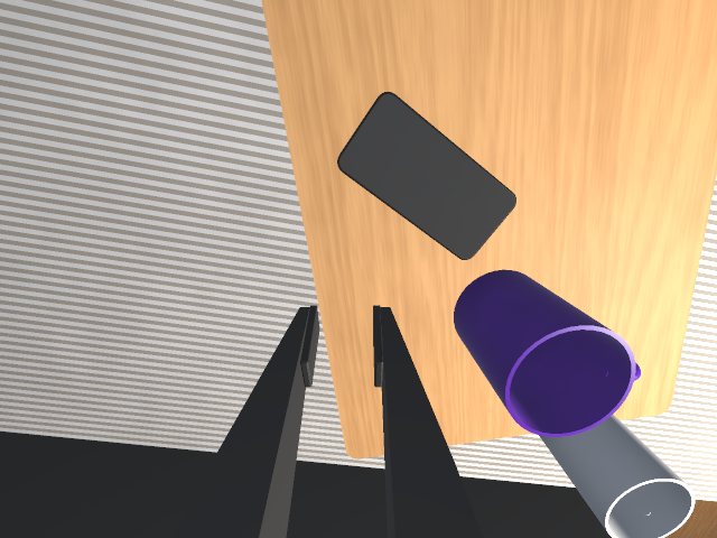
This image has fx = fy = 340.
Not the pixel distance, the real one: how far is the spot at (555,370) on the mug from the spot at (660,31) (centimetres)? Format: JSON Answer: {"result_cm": 27.9}
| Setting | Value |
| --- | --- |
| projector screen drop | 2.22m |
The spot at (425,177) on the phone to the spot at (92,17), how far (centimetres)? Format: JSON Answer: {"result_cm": 26.8}
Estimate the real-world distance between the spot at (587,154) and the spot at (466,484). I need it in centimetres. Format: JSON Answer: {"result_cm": 59}
